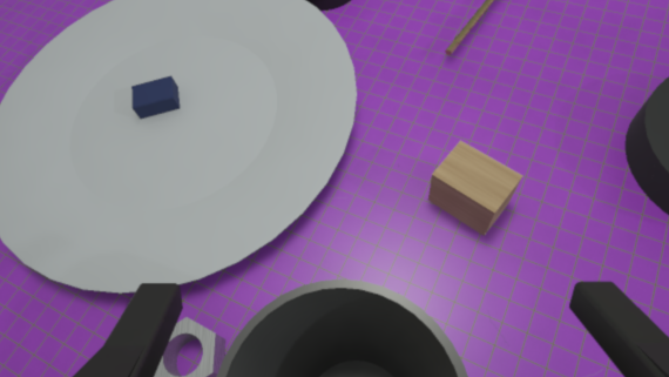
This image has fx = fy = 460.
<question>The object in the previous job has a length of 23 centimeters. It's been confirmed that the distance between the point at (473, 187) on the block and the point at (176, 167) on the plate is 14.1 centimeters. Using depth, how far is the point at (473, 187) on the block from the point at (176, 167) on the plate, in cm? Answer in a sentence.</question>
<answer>The answer is 14.1 centimeters.</answer>
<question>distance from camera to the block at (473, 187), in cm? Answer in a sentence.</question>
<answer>It's 18.1 centimeters away.</answer>
